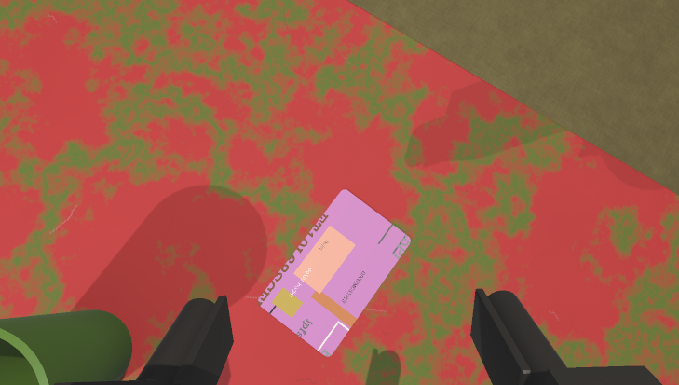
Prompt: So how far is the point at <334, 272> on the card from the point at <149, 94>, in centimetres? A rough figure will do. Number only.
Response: 16

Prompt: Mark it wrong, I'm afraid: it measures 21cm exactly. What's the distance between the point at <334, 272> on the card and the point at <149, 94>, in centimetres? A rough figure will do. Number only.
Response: 21

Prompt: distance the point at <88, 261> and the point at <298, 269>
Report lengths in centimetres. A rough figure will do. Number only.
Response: 16

